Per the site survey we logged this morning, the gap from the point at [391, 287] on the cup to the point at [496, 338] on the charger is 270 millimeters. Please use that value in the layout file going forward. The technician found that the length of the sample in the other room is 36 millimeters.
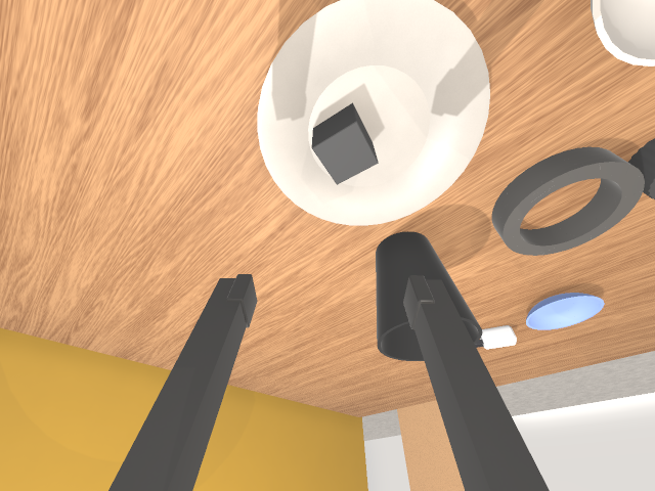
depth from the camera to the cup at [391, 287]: 215 millimeters
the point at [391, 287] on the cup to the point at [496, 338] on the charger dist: 270 millimeters
